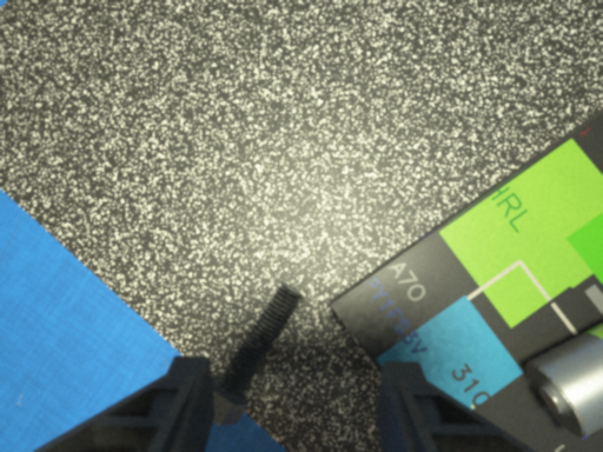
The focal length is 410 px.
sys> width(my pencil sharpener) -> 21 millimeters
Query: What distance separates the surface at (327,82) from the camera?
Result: ~196 millimeters
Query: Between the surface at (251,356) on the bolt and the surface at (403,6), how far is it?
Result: ~178 millimeters
